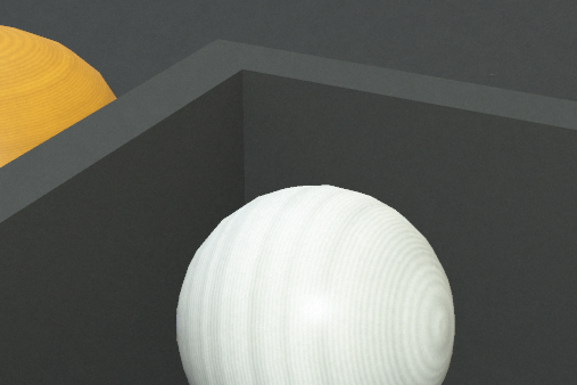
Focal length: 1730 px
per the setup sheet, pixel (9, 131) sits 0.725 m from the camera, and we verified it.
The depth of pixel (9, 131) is 0.725 m.
